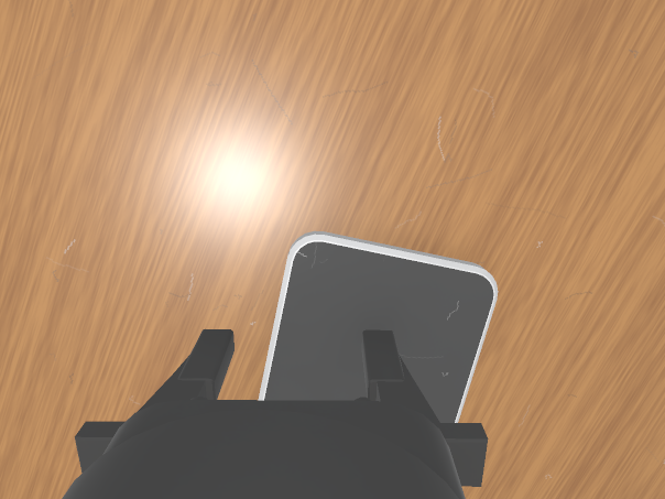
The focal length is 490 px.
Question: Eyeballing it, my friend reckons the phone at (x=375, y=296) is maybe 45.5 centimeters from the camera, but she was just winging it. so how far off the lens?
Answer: 16 centimeters

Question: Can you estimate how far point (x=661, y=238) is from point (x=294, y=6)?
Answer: 14.2 centimeters

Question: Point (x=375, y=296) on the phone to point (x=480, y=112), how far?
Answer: 6.7 centimeters

